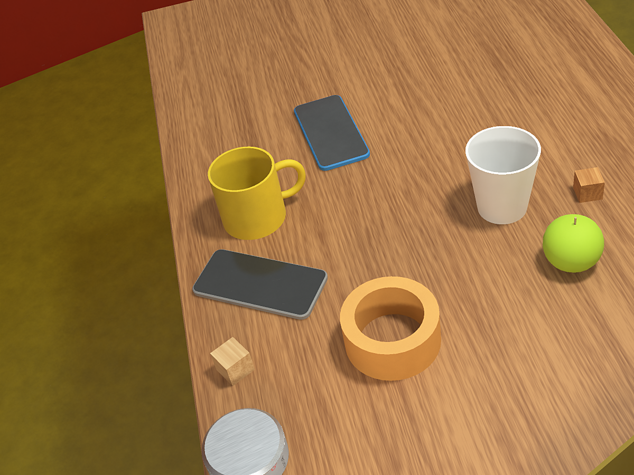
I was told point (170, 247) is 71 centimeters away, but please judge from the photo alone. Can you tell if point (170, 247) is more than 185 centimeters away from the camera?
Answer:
yes
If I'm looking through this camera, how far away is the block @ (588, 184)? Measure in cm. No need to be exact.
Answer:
Looks like 106 centimeters.
